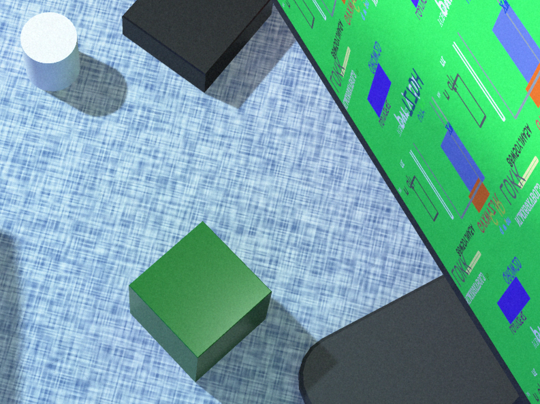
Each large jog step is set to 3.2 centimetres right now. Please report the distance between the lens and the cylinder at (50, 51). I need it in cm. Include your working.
True size: about 4.8 cm
Edges: (45, 12), (55, 90)
Size in pixels = sqrt((55 - 45)^2 + (90 - 12)^2) = 79 px
Focal length: about 1590 px
Distance from the camera = focal length * true size / size in pixels = 1590 * 4.8 / 79 = 96.6 cm
